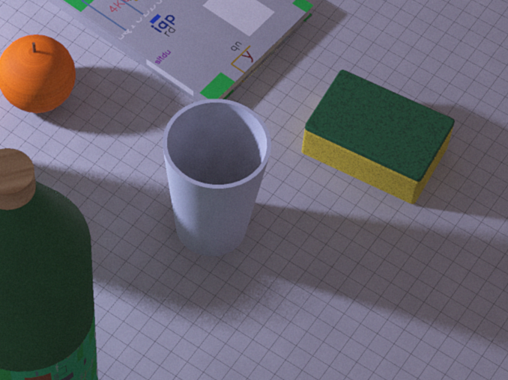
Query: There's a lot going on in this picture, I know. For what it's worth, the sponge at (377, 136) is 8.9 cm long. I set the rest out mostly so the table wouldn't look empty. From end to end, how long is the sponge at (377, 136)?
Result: No need to estimate: it's 8.9 cm.
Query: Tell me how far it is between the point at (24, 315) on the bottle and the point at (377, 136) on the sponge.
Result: It comes to 35.4 cm.
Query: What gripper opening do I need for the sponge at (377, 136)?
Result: 6.3 cm wide.
